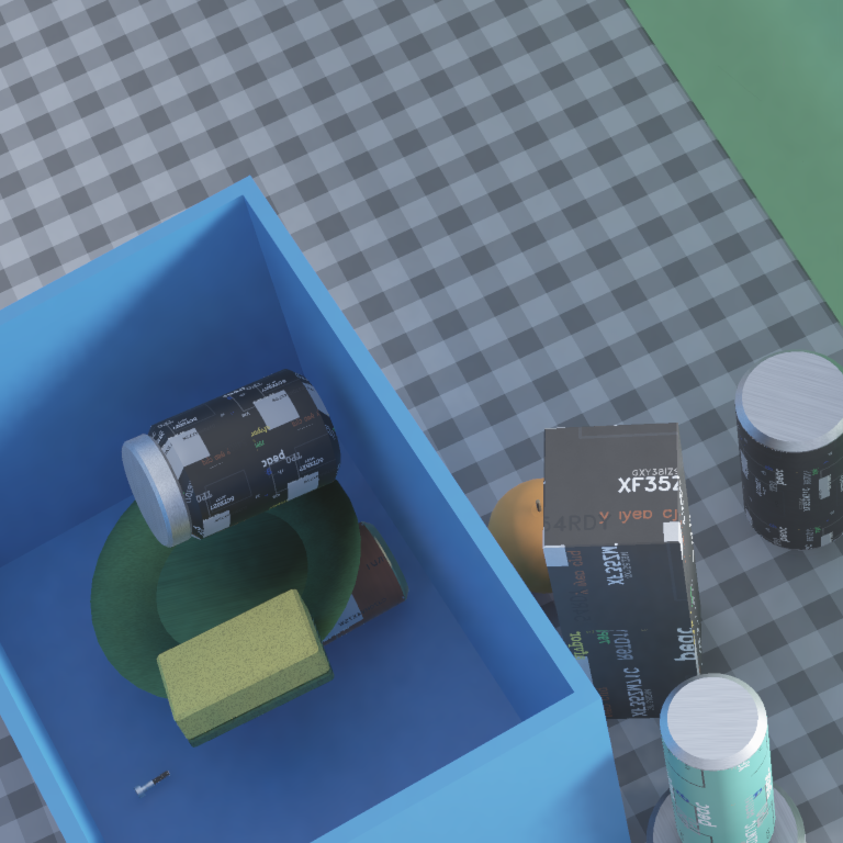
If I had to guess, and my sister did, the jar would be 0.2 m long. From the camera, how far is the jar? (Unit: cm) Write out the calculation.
True size ≈ 11.8 cm
Endpoints: (136, 499), (328, 417)
Size in the image = sqrt((328 - 136)^2 + (499 - 417)^2) = 209 px
Focal length ≈ 2730 px
Depth = focal length * true size / size in the image = 2730 * 11.8 / 209 = 154.1 cm
